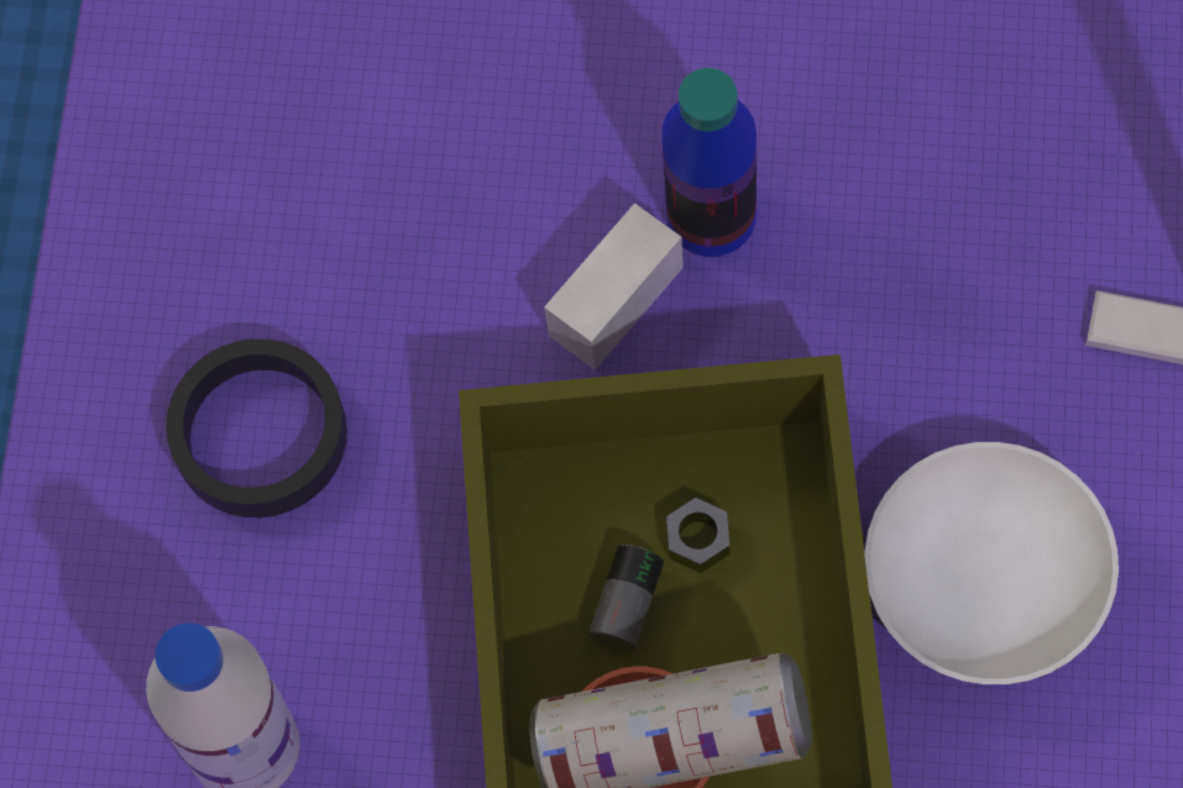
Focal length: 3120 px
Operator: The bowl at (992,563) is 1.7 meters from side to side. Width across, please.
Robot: I think there's been a mix-up: it looks like 0.13 meters, not 1.7 meters.
